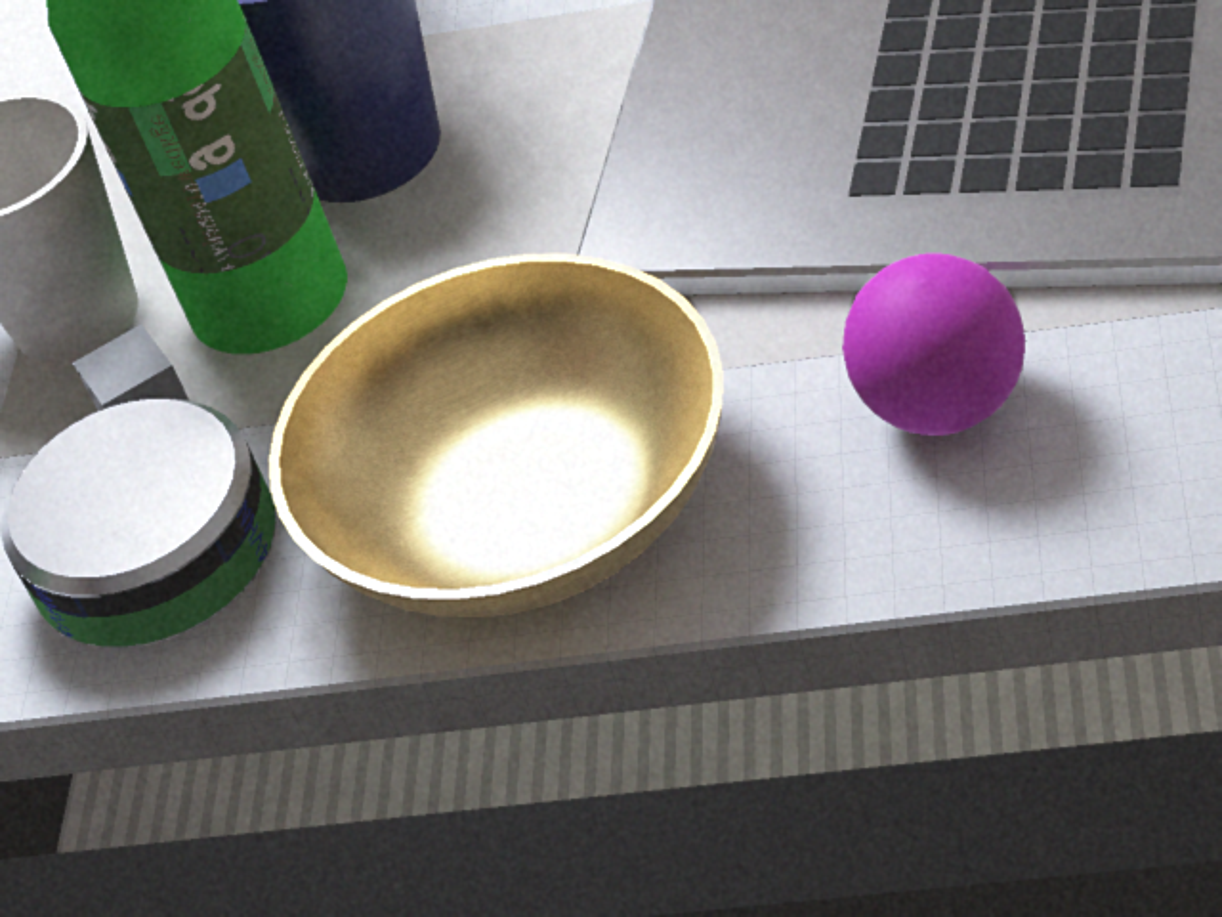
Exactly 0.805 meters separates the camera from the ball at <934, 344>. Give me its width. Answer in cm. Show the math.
Depth = 80.5 cm, as given
Edges: (842, 343), (1024, 343)
Size in pixels = 1024 - 842 = 182 px
Focal length ≈ 2710 px
True size = depth * size in pixels / focal length = 80.5 * 182 / 2710 = 5.4 cm
